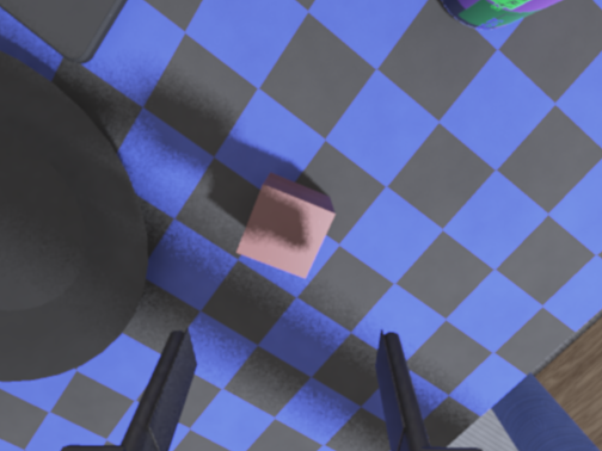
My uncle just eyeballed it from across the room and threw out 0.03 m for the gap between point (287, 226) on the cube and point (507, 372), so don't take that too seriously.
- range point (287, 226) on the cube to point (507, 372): 0.22 m.
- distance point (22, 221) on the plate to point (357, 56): 0.24 m.
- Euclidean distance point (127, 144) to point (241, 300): 0.13 m.
